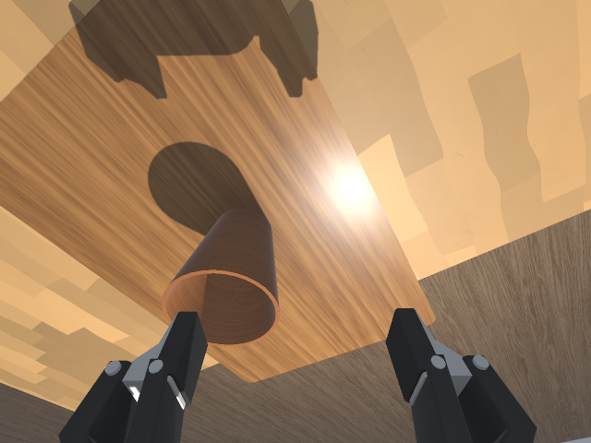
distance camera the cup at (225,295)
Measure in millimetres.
253 mm from the camera.
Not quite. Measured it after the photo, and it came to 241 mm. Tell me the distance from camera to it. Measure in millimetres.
According to the information above, 241 mm.
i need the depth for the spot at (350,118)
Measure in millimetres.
214 mm from the camera.
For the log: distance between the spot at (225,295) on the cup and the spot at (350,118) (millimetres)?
Straight line: 191 mm.
